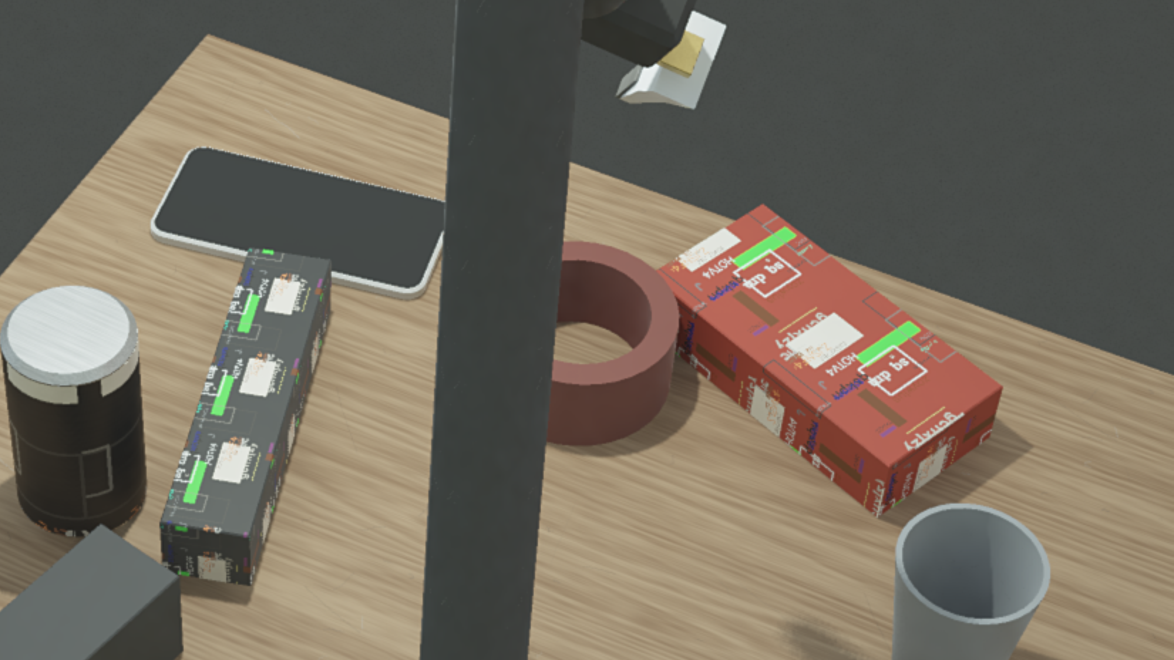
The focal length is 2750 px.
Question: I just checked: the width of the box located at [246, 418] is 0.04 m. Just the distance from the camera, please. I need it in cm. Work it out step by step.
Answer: True size = 4.0 cm (your figure)
Endpoints: (200, 402), (294, 429)
Size in pixels = sqrt((294 - 200)^2 + (429 - 402)^2) = 98 px
Depth = focal length * true size / size in pixels = 2750 * 4.0 / 98 = 112.2 cm
